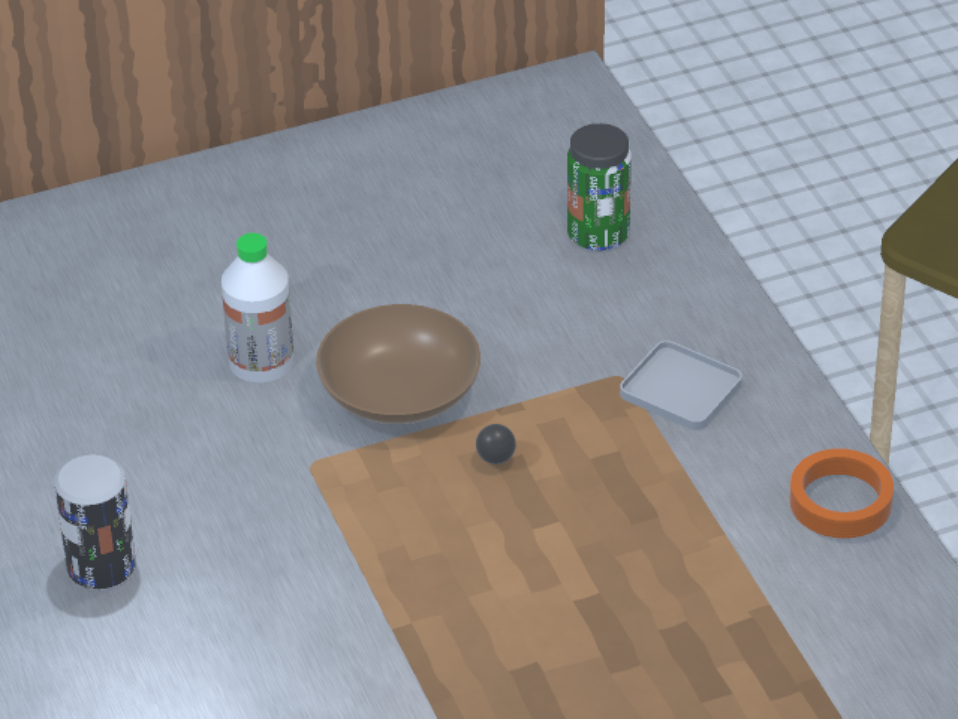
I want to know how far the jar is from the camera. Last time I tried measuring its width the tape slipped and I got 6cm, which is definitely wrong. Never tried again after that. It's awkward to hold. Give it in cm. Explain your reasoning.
True size ≈ 6.4 cm
Edge pixels: (568, 186), (629, 186)
Size in the image = 629 - 568 = 61 px
Focal length ≈ 3300 px
Depth = focal length * true size / size in the image = 3300 * 6.4 / 61 = 346.2 cm
